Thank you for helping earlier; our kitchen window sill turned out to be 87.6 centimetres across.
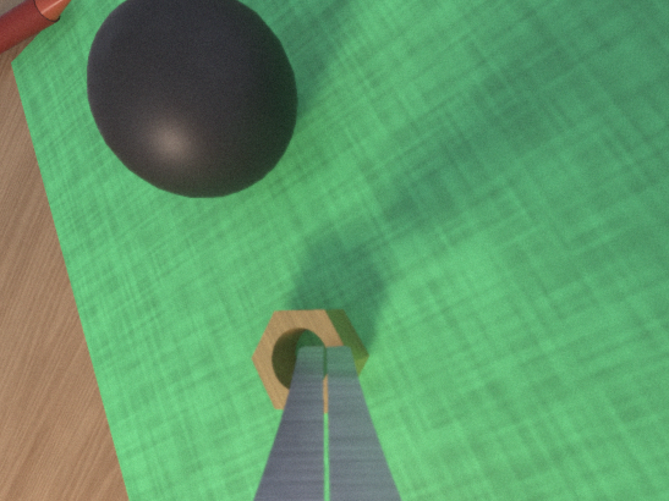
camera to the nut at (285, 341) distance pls ~14.6 centimetres
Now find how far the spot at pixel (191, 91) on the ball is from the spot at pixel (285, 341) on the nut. ~8.5 centimetres
